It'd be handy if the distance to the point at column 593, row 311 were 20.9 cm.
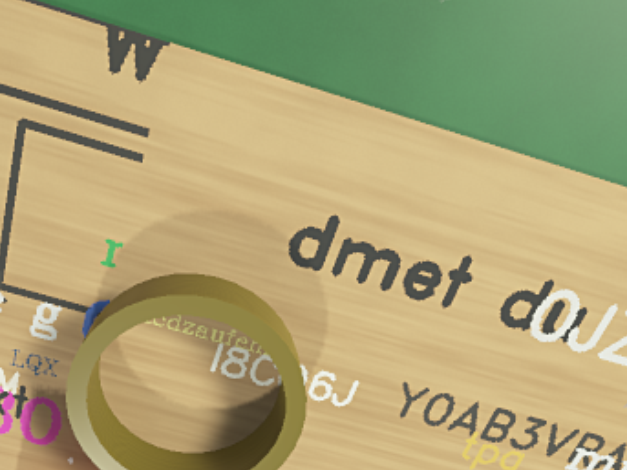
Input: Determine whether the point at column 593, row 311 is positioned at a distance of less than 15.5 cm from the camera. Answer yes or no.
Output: no
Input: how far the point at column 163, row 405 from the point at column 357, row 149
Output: 12.8 cm
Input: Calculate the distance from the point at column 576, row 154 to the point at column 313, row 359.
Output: 11.8 cm
